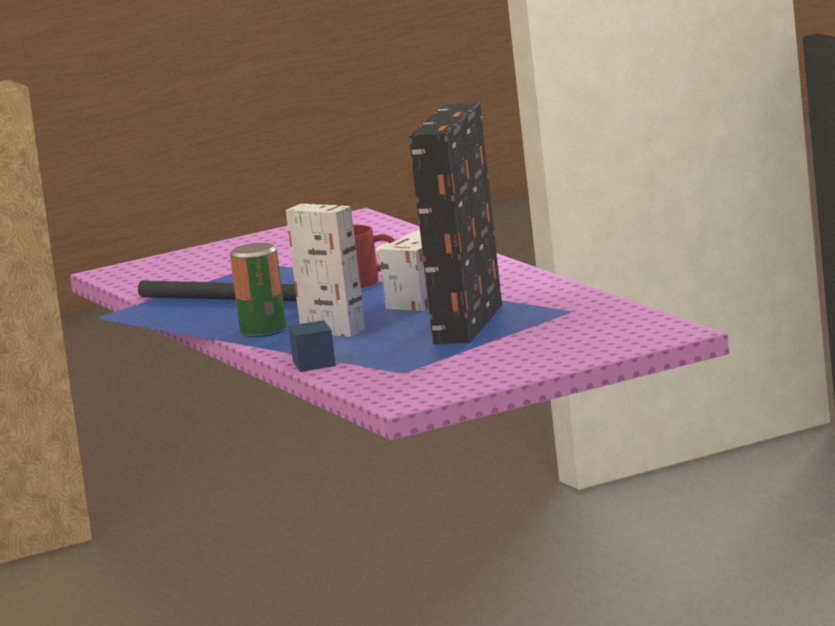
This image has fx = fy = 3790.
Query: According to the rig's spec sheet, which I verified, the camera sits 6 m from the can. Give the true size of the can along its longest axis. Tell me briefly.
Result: The true length of the can, not its pixel size, is 0.15 m.
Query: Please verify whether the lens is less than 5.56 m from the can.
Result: no
